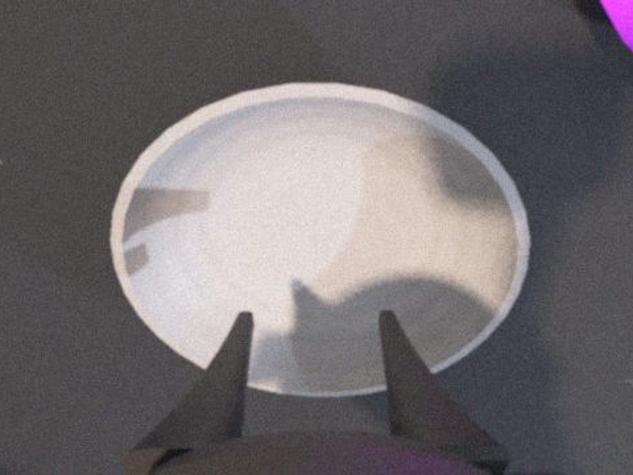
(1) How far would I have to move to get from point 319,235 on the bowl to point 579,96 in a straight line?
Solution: Approximately 0.09 m.
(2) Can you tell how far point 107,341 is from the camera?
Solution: I'd say 0.2 m.
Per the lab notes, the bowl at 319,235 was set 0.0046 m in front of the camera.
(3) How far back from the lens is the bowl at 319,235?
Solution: About 0.16 m, going by the photo. Is 0.0046 m a typo?
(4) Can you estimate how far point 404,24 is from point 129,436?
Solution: Looks like 0.24 m.
